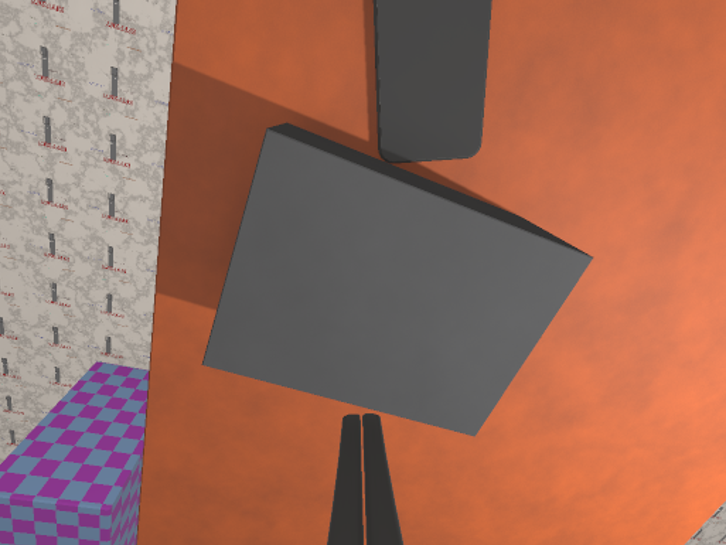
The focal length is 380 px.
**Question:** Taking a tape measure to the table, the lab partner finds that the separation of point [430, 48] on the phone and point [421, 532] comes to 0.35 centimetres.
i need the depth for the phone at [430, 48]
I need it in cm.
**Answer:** 26.5 centimetres

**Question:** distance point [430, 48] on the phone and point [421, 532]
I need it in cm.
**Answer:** I think there's been a mix-up: it looks like 52.3 centimetres, not 0.35 centimetres.

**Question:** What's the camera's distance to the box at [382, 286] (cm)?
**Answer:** 22.9 centimetres

